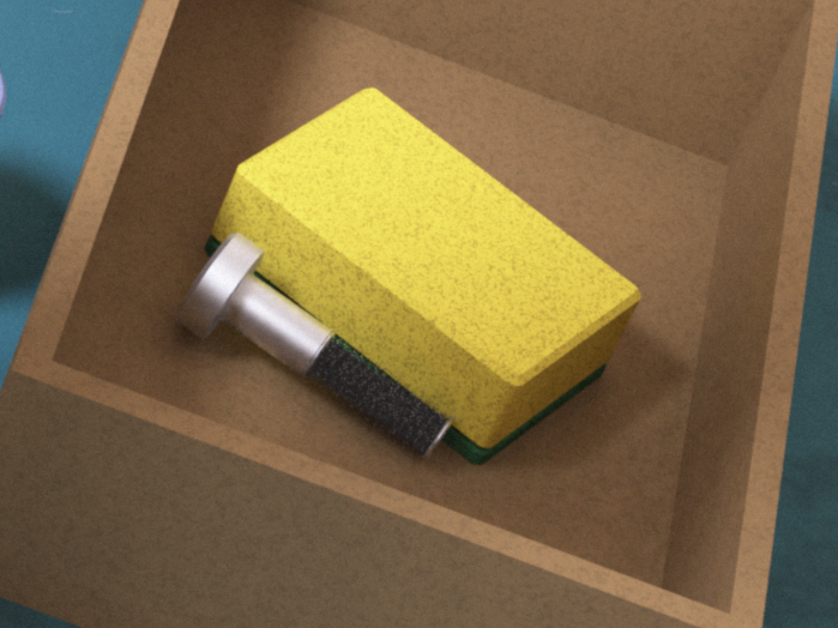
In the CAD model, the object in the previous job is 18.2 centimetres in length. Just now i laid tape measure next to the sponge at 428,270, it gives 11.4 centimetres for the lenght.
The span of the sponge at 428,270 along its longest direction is 11.4 centimetres.
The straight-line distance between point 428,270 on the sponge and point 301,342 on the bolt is 4.3 centimetres.
